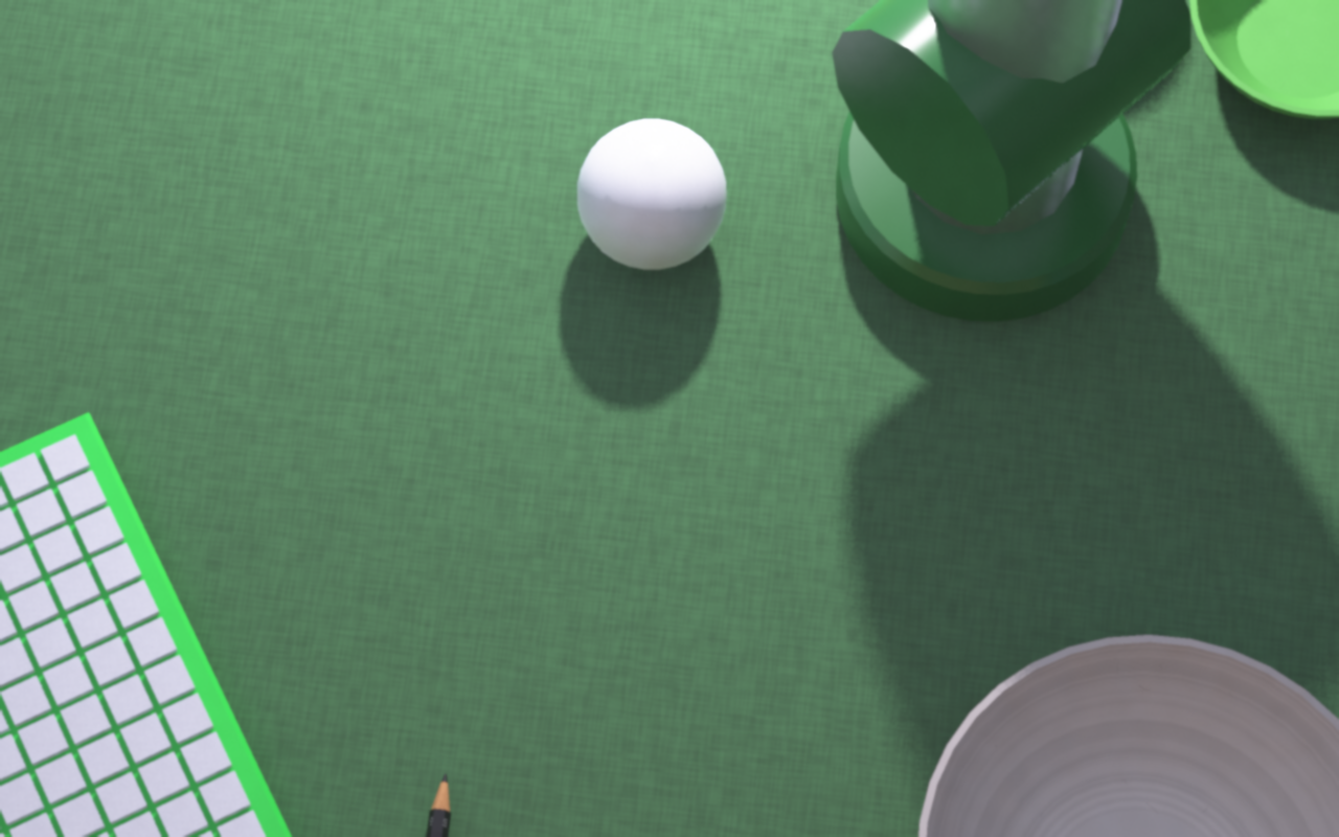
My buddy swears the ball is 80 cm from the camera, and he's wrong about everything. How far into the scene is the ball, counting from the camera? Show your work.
Actual size: about 6.5 cm
Endpoints: (577, 194), (725, 194)
Size in pixels = 725 - 577 = 148 px
Focal length: about 2910 px
Distance from the camera = focal length * actual size / size in pixels = 2910 * 6.5 / 148 = 127.8 cm
